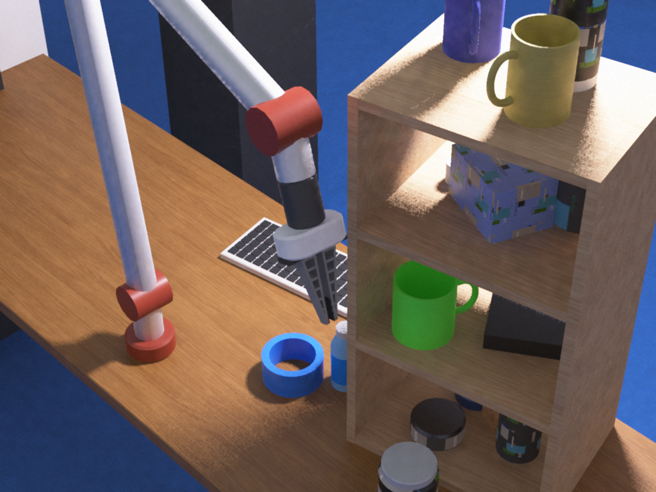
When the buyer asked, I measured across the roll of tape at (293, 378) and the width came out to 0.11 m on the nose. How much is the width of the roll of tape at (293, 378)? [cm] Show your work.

True size ≈ 11.0 cm (given)
So the width is 11.0 cm.
